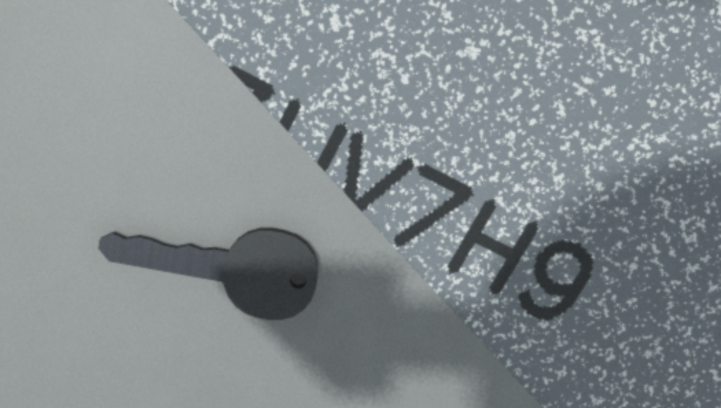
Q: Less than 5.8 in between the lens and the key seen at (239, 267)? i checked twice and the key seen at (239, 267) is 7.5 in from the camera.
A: nope
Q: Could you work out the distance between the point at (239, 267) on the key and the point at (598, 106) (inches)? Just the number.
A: 3
